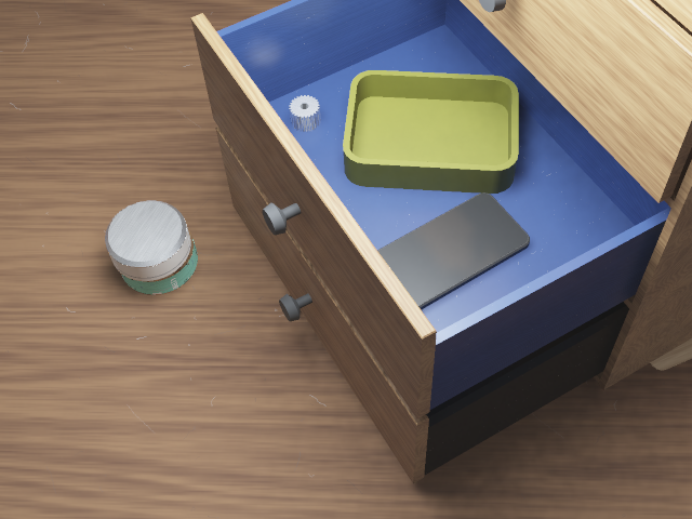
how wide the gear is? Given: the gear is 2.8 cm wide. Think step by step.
Real span ≈ 2.8 cm (given)
There's nothing to calculate: the width is 2.8 cm.
